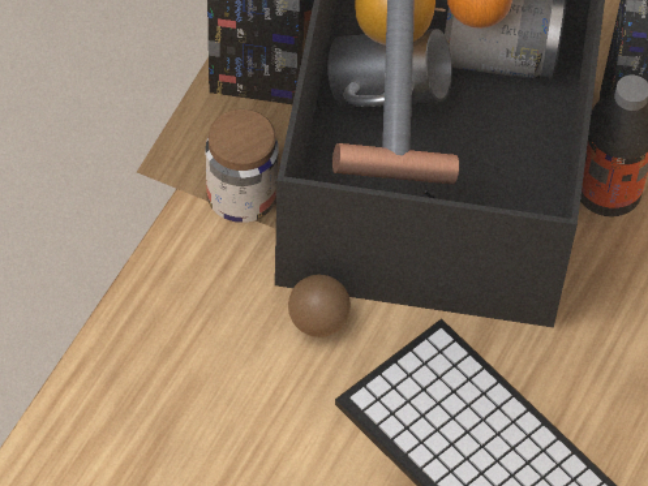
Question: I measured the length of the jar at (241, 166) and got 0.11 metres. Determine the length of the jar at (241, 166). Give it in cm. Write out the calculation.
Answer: True size ≈ 11.0 cm (from the question)
There's nothing to calculate: the length is 11.0 cm.
